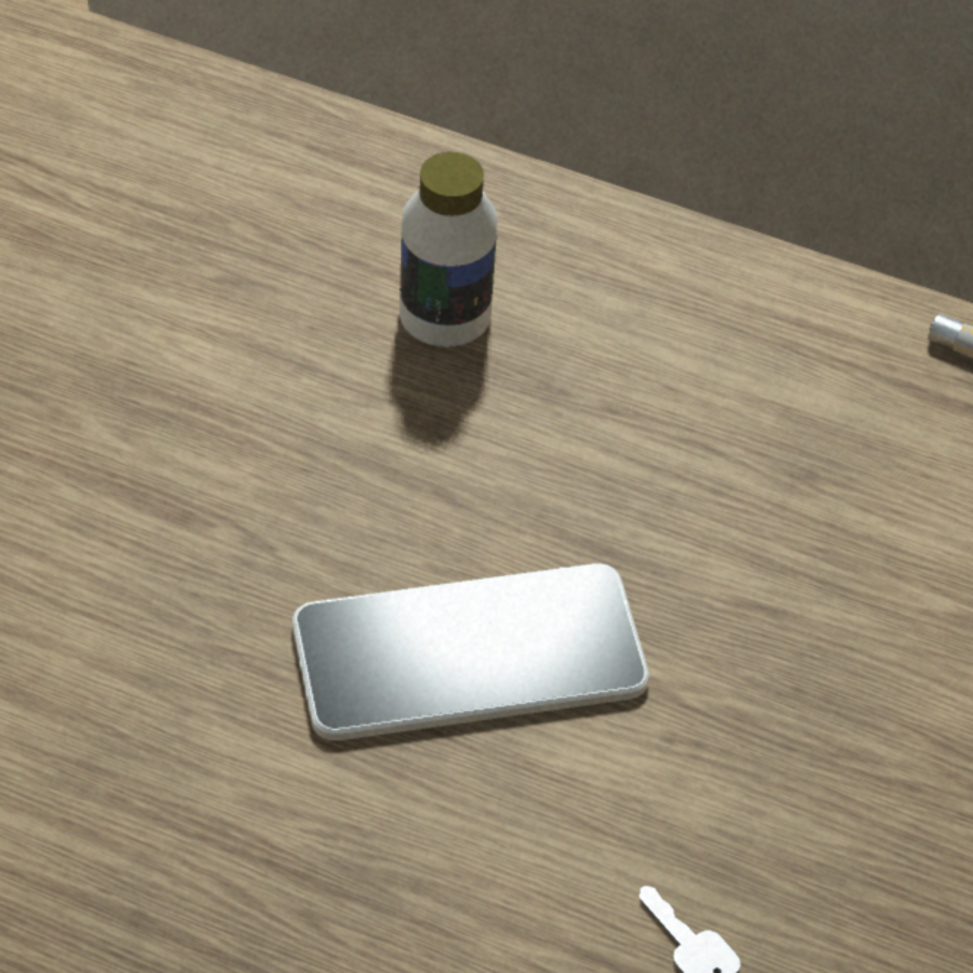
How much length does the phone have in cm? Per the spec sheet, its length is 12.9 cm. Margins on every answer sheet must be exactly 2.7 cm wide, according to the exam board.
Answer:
12.9 cm
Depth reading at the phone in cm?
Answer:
106.3 cm
